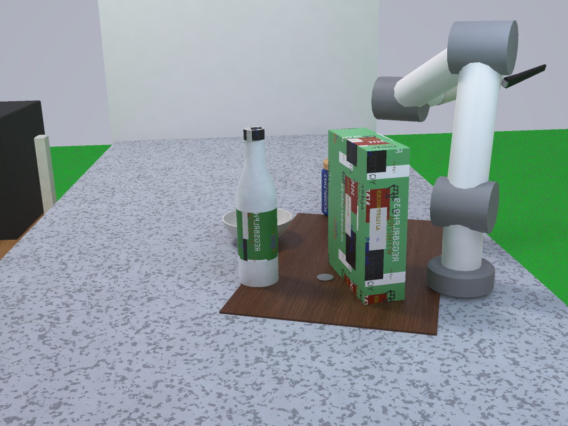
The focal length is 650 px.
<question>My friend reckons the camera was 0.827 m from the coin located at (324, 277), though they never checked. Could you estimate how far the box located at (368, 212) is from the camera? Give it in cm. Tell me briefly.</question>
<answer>I'd say 85.7 cm.</answer>
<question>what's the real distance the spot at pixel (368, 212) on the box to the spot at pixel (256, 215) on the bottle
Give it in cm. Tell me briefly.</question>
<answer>16.6 cm or so.</answer>
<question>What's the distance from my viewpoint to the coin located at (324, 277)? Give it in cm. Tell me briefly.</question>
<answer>Close to 98.4 cm.</answer>
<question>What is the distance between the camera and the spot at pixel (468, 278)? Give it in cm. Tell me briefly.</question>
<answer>Roughly 89.6 cm.</answer>
